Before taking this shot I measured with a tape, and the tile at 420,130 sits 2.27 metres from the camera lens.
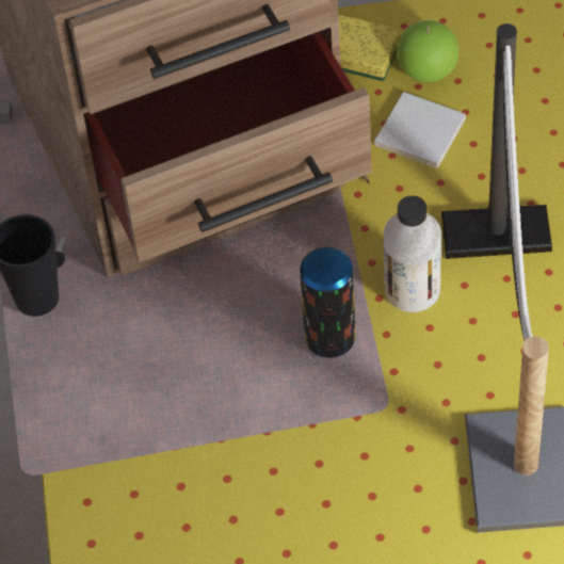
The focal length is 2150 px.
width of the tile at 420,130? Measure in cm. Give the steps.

Distance from the camera = 227.0 cm (as stated)
Edges: (389, 118), (452, 141)
Size in pixels = √((452 − 389)² + (141 − 118)²) = 67 px
Actual size = distance from the camera × size in pixels / focal length = 227.0 × 67 / 2150 = 7.1 cm
